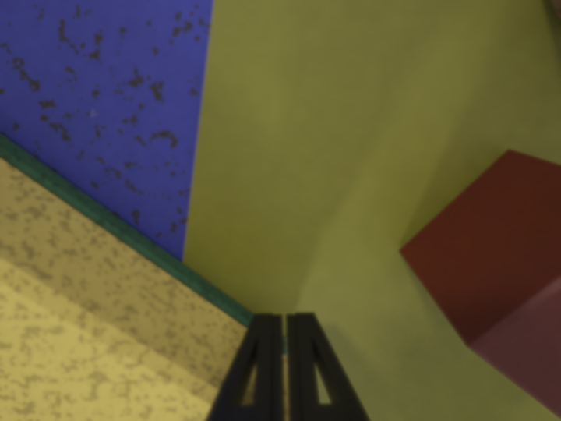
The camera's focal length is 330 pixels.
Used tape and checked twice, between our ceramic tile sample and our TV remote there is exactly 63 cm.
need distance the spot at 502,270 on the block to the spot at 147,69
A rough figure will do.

As the crow flies, the spot at 502,270 on the block to the spot at 147,69 is 8 cm.

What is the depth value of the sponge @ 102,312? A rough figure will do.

The distance between the lens and the sponge @ 102,312 is 6 cm.

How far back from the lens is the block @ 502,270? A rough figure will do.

The distance from the camera to the block @ 502,270 is 6 cm.

